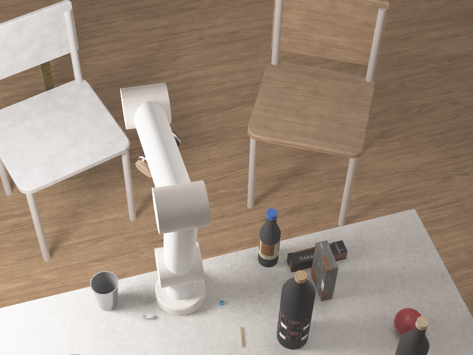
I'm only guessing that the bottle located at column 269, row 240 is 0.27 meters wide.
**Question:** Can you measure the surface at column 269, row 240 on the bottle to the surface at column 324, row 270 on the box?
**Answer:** about 0.18 meters

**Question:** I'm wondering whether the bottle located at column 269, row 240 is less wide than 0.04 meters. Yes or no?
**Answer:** no

